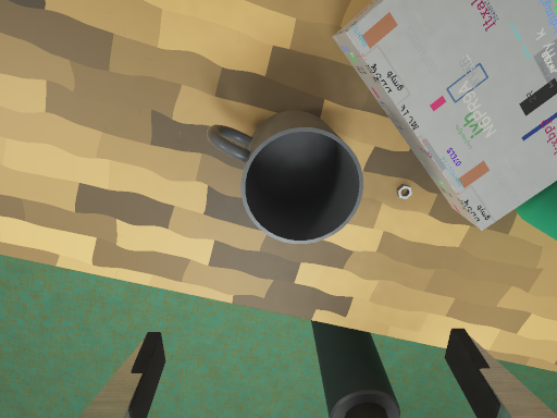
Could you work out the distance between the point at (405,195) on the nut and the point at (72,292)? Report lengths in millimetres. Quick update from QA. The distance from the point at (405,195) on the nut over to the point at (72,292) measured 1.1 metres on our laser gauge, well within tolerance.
1100 mm
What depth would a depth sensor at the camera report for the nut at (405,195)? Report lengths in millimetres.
approximately 299 mm
